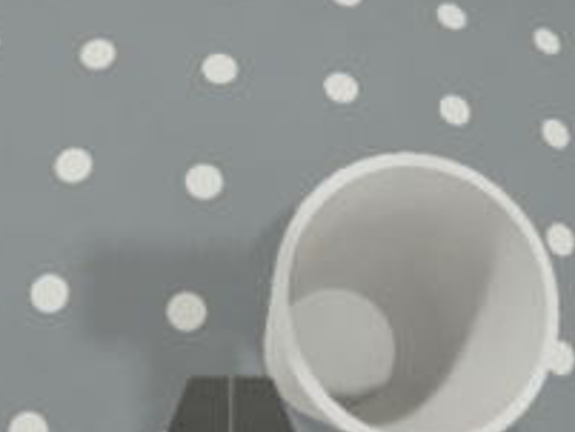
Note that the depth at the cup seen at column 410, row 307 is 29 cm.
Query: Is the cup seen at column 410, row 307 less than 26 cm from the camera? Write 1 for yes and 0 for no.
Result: 0
